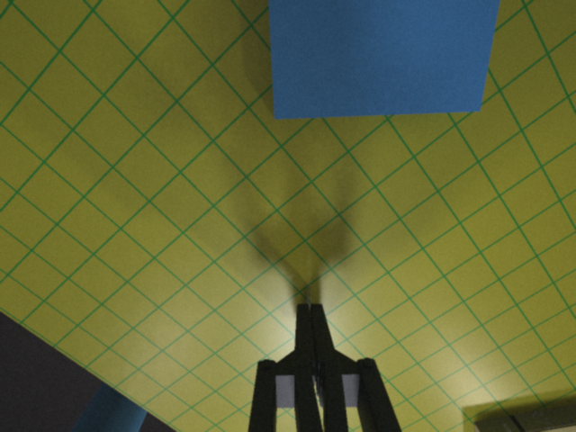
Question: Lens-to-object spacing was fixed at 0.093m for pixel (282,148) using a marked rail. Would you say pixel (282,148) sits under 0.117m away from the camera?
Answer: Yes

